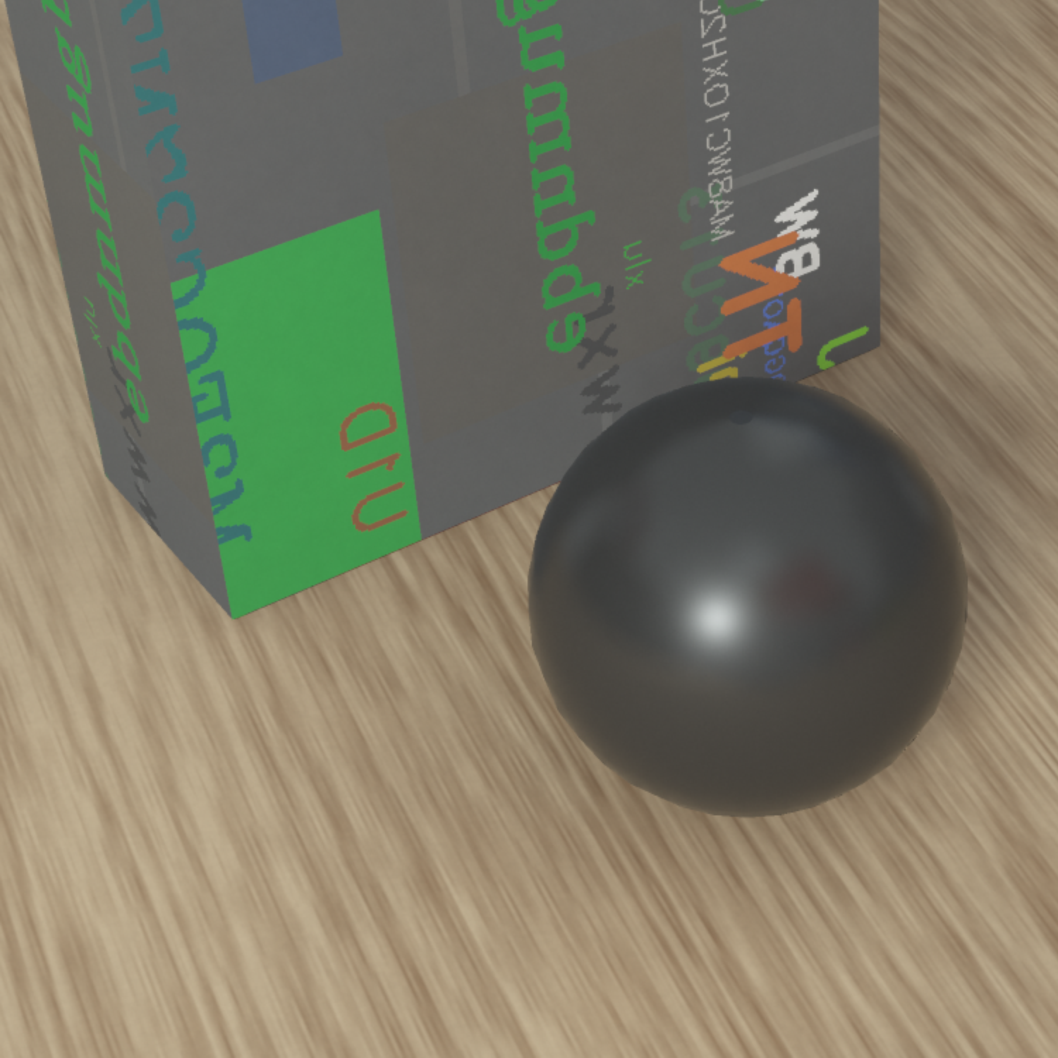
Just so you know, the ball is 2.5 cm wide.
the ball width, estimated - 2.5 cm
